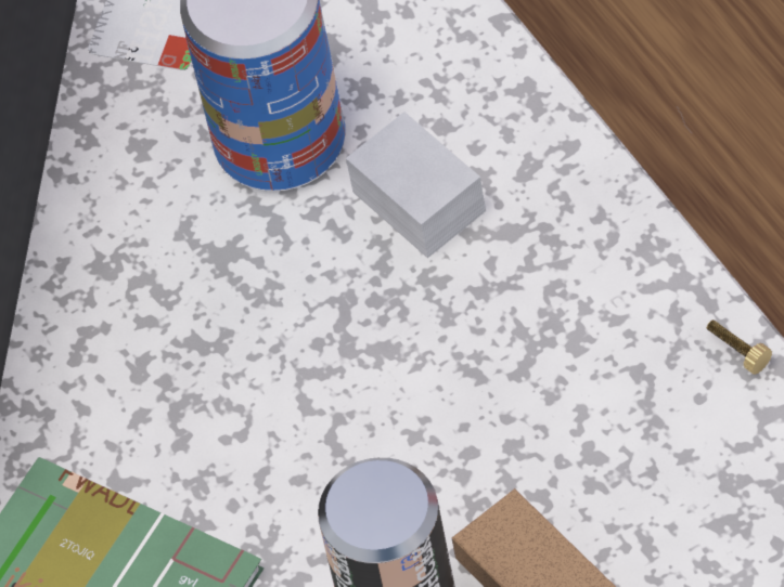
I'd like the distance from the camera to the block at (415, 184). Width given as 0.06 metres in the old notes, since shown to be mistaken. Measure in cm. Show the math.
Physical size: about 6.3 cm
Endpoints: (367, 141), (465, 227)
Apparent size = sqrt((465 - 367)^2 + (227 - 141)^2) = 130 px
Focal length: about 5000 px
Depth = focal length * physical size / apparent size = 5000 * 6.3 / 130 = 242.3 cm
